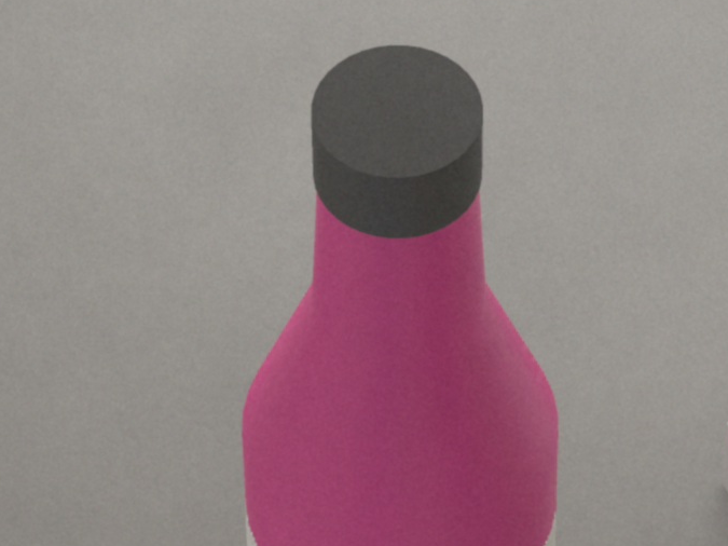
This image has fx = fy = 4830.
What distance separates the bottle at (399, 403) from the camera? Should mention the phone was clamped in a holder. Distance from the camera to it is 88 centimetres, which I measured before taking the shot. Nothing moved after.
88 centimetres
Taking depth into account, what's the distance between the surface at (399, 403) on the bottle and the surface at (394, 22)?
about 29.3 centimetres
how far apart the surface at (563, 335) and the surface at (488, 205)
about 4.1 centimetres
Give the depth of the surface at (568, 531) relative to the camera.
about 106.9 centimetres
